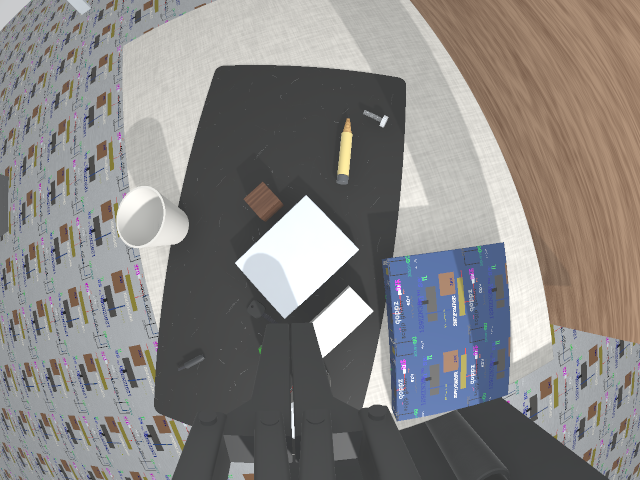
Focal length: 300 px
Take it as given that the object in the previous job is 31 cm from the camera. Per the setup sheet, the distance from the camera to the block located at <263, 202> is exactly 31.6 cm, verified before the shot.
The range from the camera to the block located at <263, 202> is 31.6 cm.
